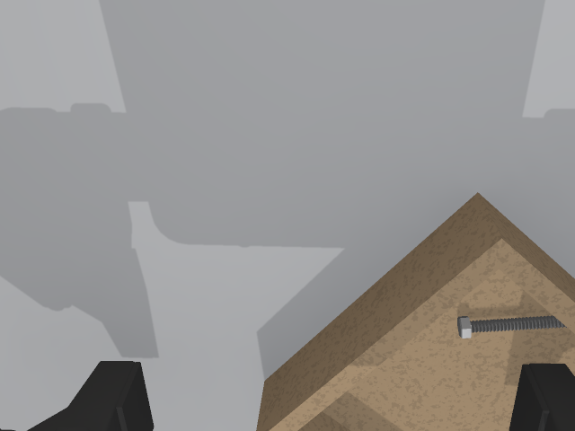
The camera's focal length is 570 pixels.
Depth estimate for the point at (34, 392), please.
158 millimeters

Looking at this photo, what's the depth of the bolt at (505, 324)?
128 millimeters

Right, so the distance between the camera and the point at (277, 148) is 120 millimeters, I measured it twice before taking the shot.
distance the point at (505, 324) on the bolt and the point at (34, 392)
126 millimeters

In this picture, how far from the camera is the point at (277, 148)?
120 millimeters

